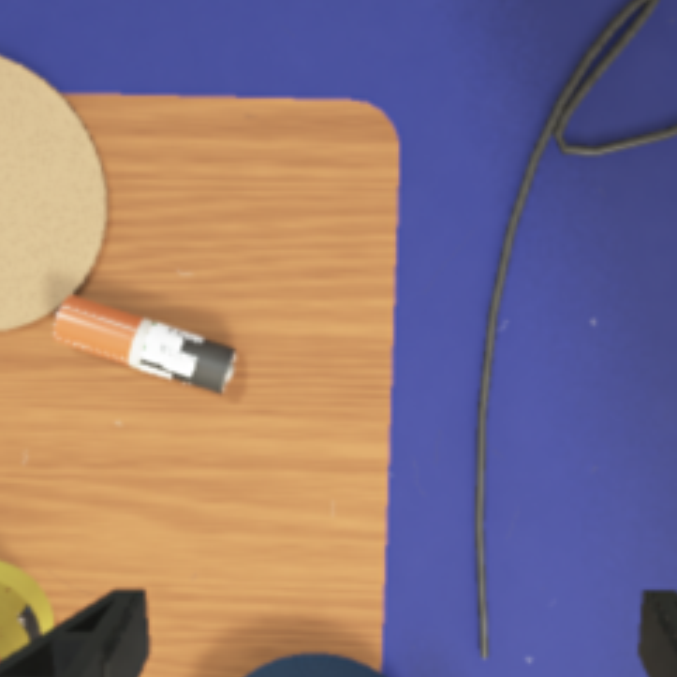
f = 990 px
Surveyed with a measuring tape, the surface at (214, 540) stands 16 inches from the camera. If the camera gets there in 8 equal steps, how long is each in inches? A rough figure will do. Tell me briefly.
That would be 2 inches.
